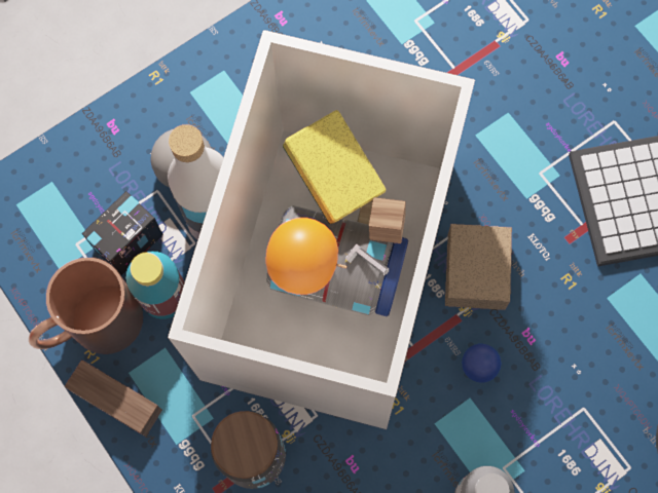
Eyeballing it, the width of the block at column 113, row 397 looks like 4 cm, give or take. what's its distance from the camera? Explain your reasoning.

Actual size ≈ 3.2 cm
Endpoints: (104, 412), (121, 384)
Size in the image = √((121 - 104)² + (412 - 384)²) = 33 px
Focal length ≈ 1130 px
Distance from the camera = focal length · actual size / size in the image = 1130 · 3.2 / 33 = 109.6 cm
